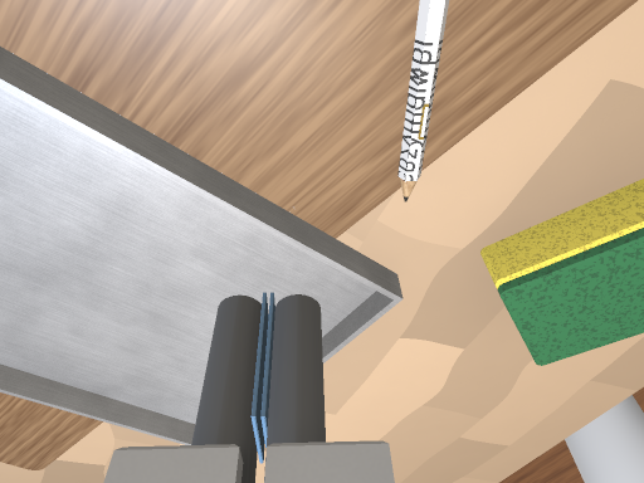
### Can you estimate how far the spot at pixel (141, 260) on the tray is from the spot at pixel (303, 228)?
Approximately 8.1 cm.

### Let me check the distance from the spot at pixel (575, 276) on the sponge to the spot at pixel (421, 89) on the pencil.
Approximately 10.3 cm.

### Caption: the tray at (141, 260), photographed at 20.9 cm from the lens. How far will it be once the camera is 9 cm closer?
11.9 cm.

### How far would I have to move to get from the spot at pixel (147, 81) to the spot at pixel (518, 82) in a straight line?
Approximately 13.7 cm.

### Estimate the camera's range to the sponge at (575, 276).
Approximately 18.2 cm.

